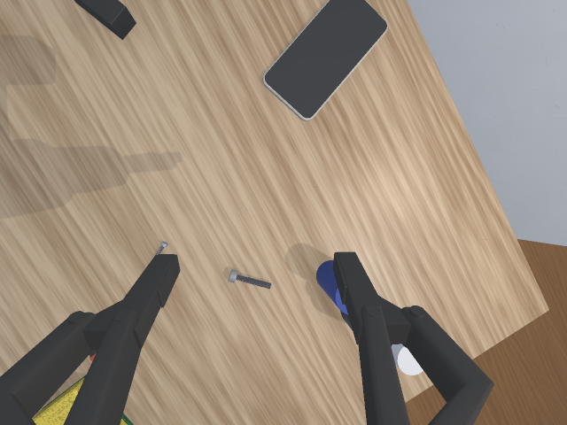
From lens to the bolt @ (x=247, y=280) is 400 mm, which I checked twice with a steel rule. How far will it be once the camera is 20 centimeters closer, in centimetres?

20 centimeters

